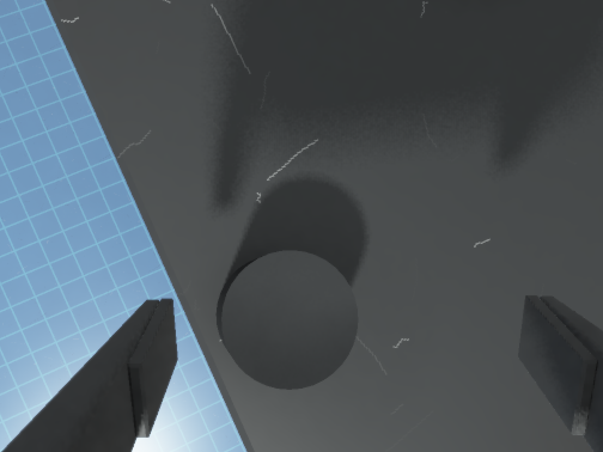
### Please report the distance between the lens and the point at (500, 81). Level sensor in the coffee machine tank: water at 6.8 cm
19.2 cm or so.

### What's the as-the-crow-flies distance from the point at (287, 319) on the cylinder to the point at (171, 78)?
Around 7.7 cm, point to point.

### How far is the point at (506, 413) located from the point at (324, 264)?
Somewhere around 7.9 cm.

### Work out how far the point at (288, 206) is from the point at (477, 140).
6.3 cm

